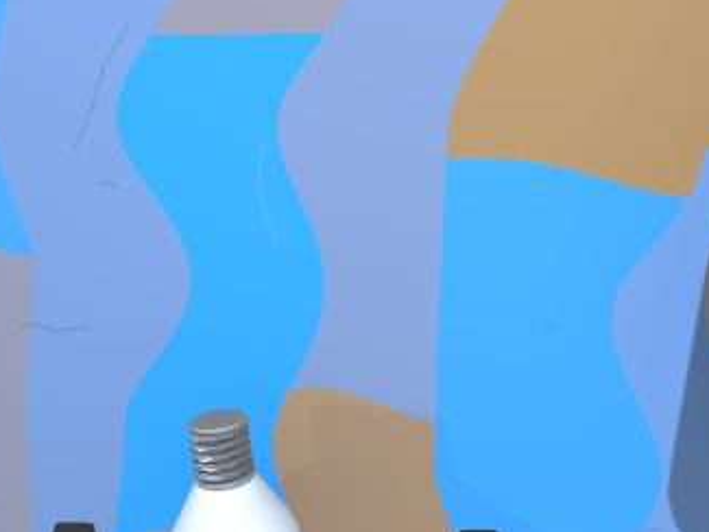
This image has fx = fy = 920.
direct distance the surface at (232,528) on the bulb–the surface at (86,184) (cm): 8.6
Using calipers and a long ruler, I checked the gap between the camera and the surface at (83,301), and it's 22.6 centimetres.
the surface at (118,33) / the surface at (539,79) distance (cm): 9.7
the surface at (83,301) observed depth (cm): 22.6
